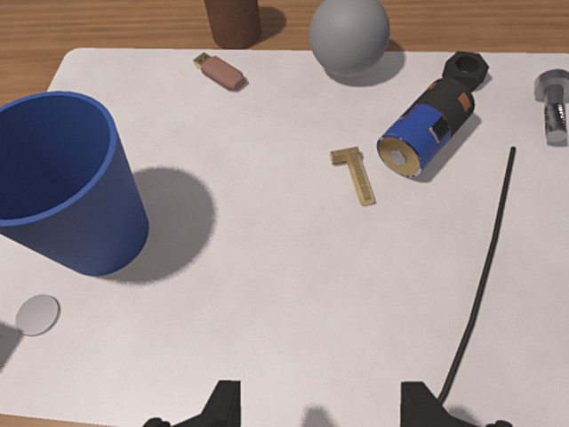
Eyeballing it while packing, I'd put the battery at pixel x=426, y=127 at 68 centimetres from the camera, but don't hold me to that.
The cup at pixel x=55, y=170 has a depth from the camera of 26 centimetres.
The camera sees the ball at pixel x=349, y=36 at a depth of 29 centimetres.
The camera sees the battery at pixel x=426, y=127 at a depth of 27 centimetres.
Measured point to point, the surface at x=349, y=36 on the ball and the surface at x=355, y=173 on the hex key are 9 centimetres apart.
